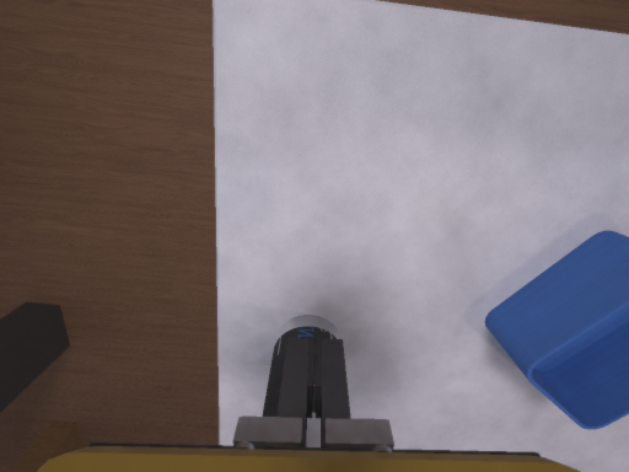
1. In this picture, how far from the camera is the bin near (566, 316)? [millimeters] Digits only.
207
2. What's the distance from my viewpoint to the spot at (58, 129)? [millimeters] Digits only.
1006
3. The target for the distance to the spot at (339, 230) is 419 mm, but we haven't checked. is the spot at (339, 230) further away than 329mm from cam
nope
